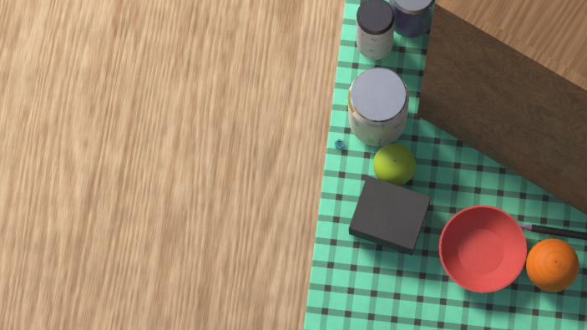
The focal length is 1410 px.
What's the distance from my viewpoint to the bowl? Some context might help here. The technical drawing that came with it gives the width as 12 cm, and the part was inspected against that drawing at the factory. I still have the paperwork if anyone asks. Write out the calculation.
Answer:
Actual span = 12.0 cm (as stated)
Endpoints: (439, 248), (526, 248)
Span in the image = 526 - 439 = 87 px
Distance from the camera = focal length * actual span / span in the image = 1410 * 12.0 / 87 = 194.5 cm
